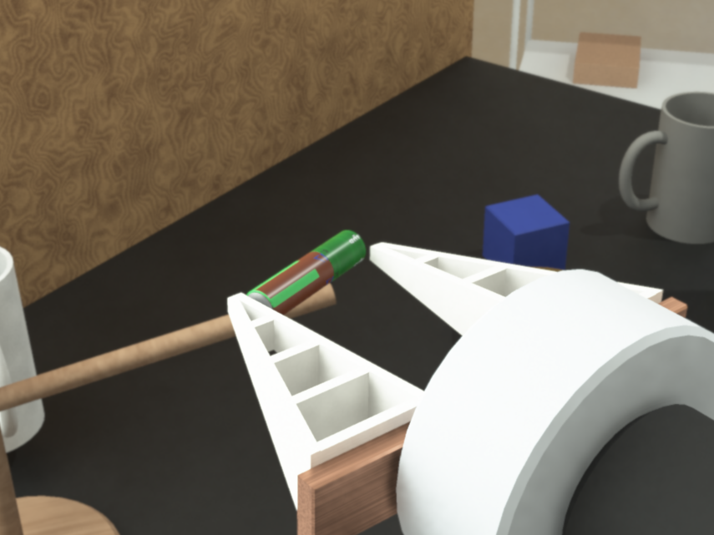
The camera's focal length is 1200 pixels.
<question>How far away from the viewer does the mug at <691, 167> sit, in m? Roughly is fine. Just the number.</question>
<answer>0.96</answer>
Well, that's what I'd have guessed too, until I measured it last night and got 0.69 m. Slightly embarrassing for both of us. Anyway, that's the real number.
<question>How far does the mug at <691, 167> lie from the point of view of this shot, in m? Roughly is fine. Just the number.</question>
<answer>0.69</answer>
